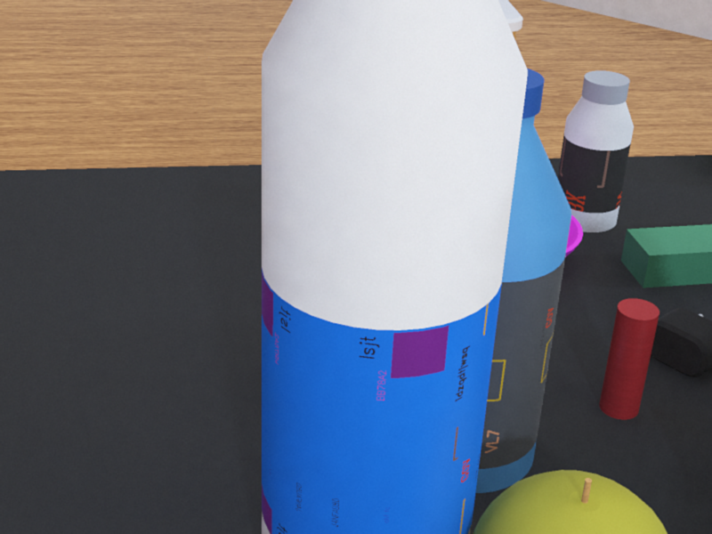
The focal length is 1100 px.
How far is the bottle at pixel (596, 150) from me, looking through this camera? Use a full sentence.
The bottle at pixel (596, 150) is at a depth of 74.1 centimetres.

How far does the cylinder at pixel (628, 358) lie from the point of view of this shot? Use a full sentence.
In camera coordinates, the cylinder at pixel (628, 358) has a depth of 56.6 centimetres.

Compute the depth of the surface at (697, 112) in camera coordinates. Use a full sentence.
In camera coordinates, the surface at (697, 112) has a depth of 309.2 centimetres.

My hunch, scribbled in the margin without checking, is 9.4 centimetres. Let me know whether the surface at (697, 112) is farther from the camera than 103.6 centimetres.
yes

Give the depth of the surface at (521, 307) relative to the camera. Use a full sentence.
The surface at (521, 307) sits 48 centimetres from the camera.

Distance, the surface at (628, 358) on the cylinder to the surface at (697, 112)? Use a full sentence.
The Euclidean distance from the surface at (628, 358) on the cylinder to the surface at (697, 112) measures 269.7 centimetres.

